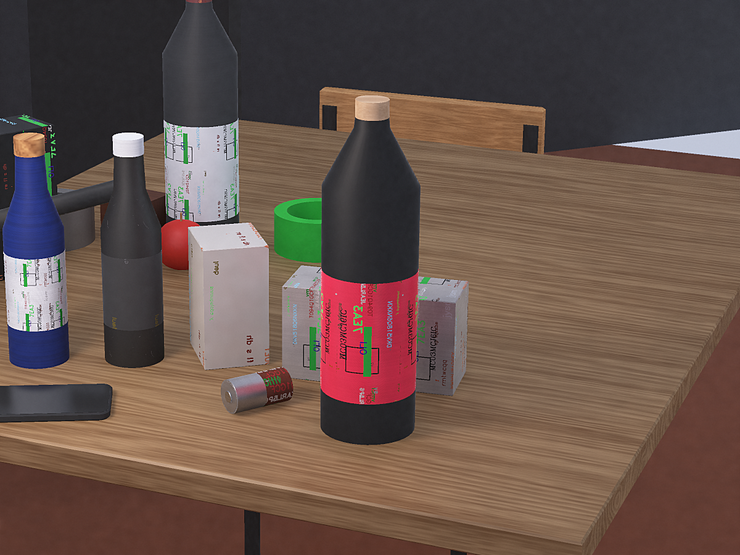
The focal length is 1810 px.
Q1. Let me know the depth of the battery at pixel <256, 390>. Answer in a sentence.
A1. That's 1.7 m.

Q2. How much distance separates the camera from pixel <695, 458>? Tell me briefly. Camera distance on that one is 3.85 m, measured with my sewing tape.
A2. 3.85 m from the camera.

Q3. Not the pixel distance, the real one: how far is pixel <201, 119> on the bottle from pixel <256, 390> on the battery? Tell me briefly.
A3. 0.5 m

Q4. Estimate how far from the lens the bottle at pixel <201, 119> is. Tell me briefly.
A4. 2.11 m.

